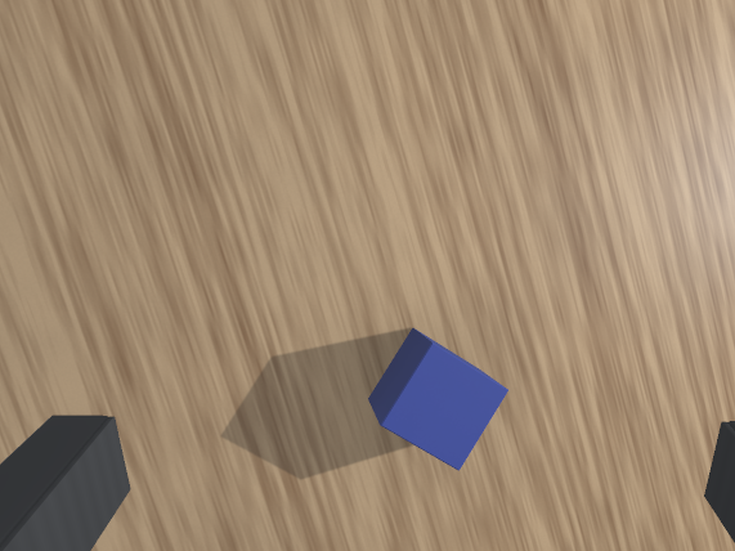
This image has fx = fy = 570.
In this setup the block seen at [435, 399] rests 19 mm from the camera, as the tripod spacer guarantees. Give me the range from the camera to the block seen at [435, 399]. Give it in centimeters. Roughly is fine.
I think there's been a mix-up: it looks like 19cm, not 19 mm.

